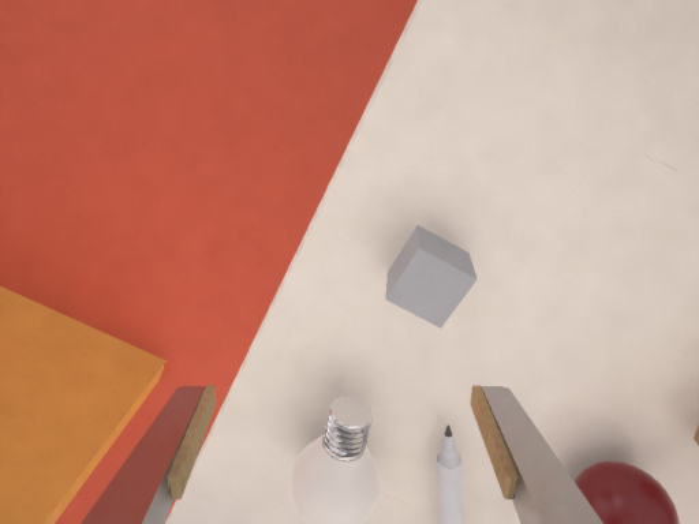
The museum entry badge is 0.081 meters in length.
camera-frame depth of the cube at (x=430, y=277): 0.229 meters
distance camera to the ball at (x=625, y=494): 0.263 meters
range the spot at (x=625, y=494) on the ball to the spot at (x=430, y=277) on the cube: 0.168 meters
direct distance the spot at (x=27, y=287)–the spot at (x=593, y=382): 1.538 meters
